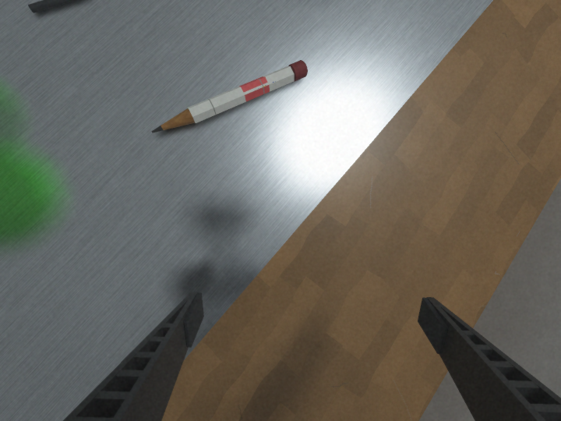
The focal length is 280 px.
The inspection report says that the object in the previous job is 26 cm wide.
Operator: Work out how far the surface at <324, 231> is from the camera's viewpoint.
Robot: 16 cm
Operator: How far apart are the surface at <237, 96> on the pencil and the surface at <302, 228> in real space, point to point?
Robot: 8 cm
